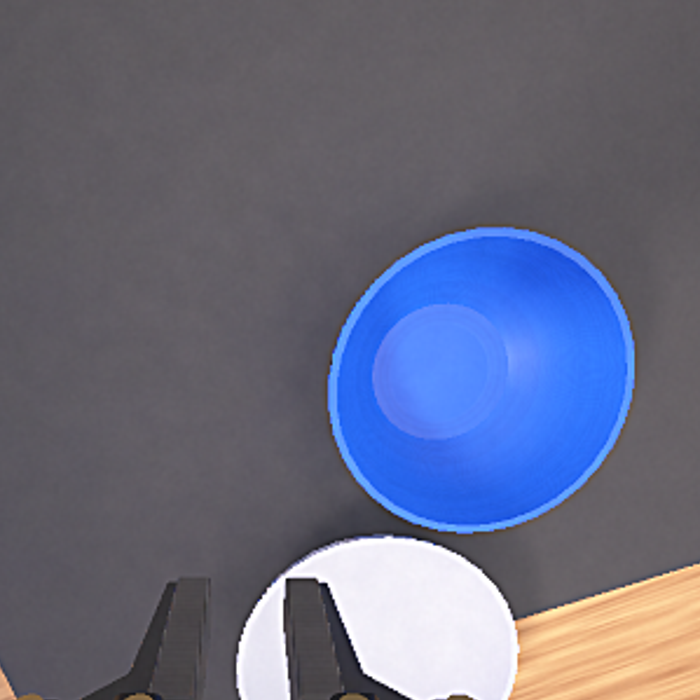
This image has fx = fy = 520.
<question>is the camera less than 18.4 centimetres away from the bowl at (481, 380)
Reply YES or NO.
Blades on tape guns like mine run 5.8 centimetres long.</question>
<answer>NO.</answer>
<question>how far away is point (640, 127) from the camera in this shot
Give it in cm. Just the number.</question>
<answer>27.3</answer>
